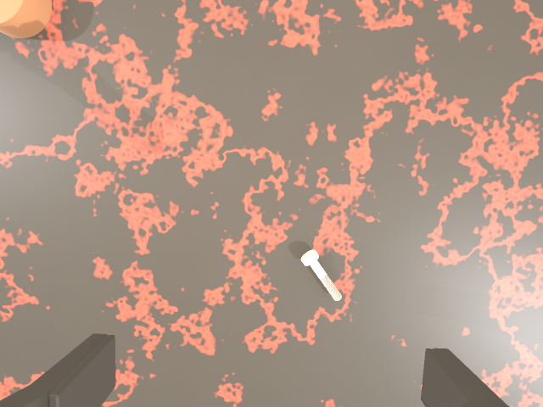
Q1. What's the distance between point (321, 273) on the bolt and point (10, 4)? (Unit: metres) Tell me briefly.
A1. Roughly 0.232 m.

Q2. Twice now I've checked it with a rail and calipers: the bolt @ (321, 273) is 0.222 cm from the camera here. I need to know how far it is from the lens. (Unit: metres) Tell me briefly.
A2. About 0.222 m, going by the photo. Is 0.222 cm a typo?

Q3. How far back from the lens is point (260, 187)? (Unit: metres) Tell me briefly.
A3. 0.222 m, roughly.

